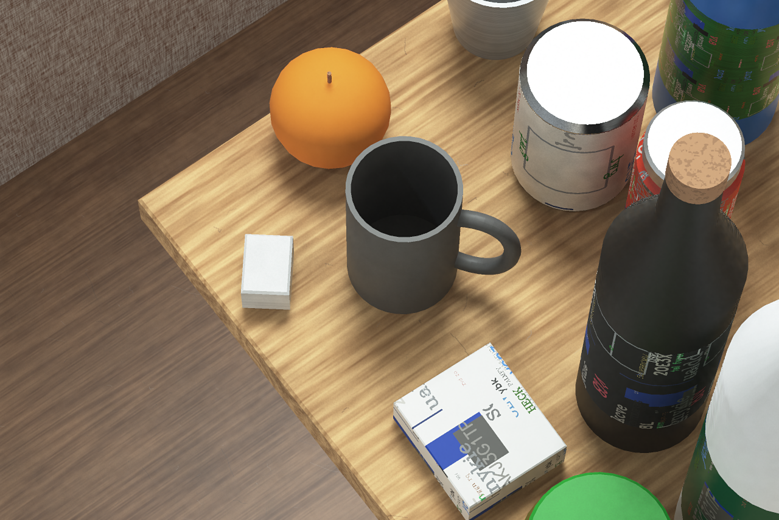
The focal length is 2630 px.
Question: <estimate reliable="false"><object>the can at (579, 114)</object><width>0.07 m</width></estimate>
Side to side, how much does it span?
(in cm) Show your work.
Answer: Distance ≈ 150.0 cm
Edge pixels: (516, 102), (640, 127)
Size in pixels = √((640 - 516)² + (127 - 102)²) = 126 px
True size = distance · size in pixels / focal length = 150.0 · 126 / 2630 = 7.2 cm
